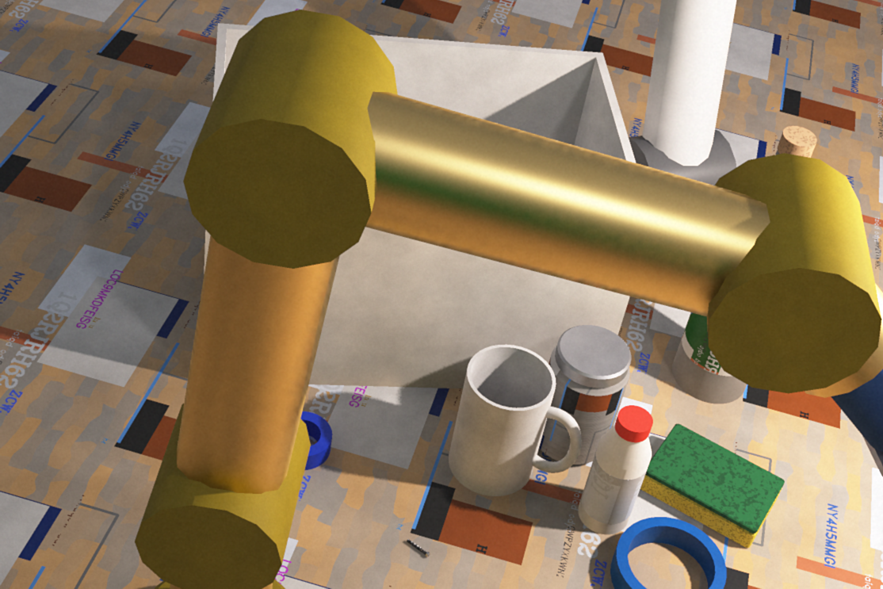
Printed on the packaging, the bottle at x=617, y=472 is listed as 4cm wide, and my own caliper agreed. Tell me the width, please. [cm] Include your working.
Real span ≈ 4.0 cm (as stated)
No estimate is needed, so the answer is 4.0 cm.
